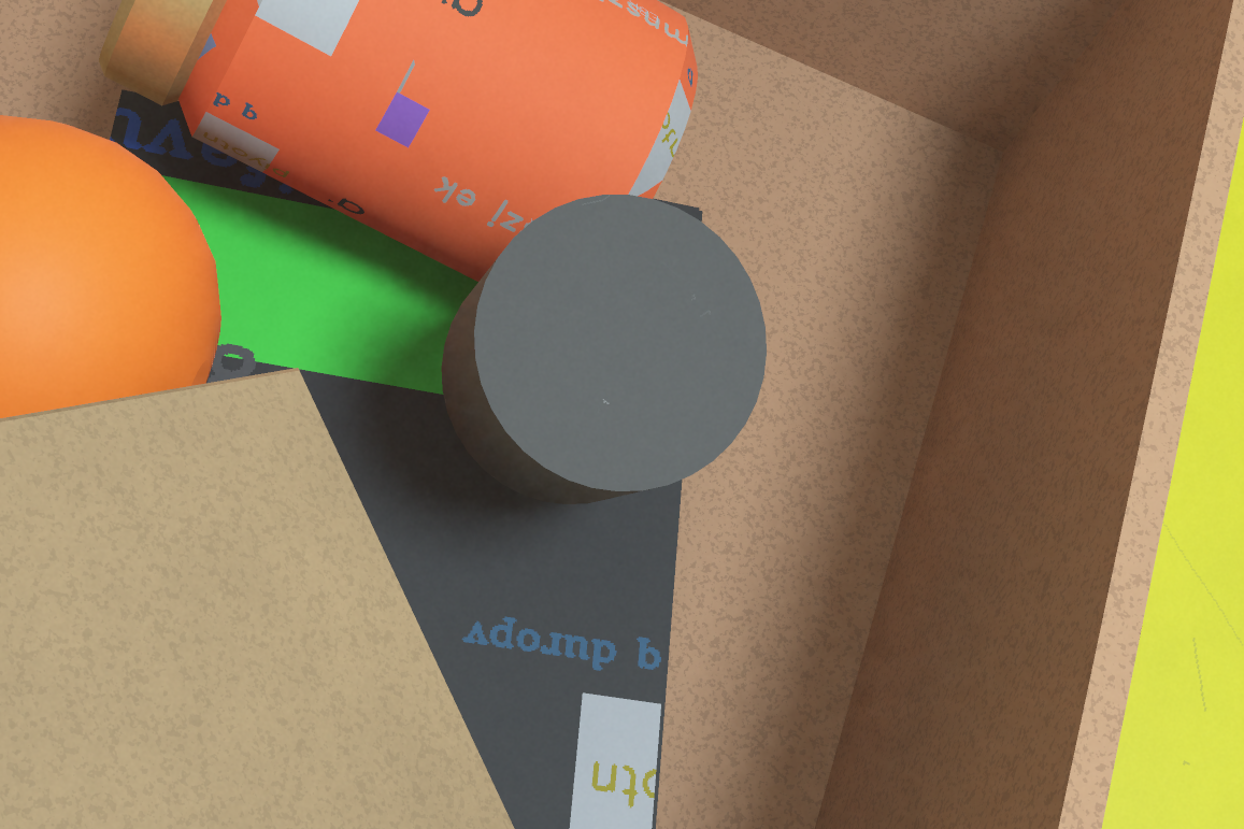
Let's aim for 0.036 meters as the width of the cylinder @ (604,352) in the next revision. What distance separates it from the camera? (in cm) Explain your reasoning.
Real size ≈ 4.6 cm
Edge pixels: (491, 266), (724, 449)
Apparent size = √((724 - 491)² + (449 - 266)²) = 296 px
Focal length ≈ 1700 px
Distance = focal length × real size / apparent size = 1700 × 4.6 / 296 = 26.4 cm
